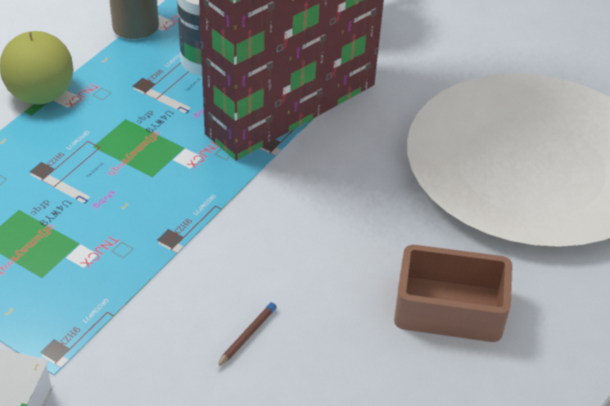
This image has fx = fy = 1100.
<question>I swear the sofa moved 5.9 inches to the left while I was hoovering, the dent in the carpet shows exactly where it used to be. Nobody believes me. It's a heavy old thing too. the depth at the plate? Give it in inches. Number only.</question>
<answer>42.9</answer>
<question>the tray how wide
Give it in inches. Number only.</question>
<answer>3.7</answer>
